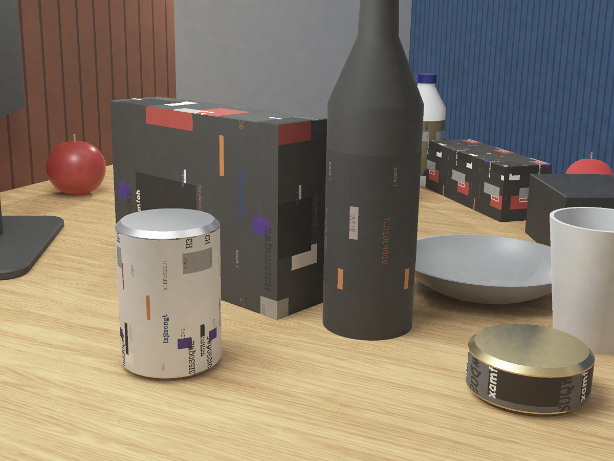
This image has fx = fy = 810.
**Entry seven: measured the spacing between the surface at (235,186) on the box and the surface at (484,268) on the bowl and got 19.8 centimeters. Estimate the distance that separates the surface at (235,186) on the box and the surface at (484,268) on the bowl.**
19.8 centimeters

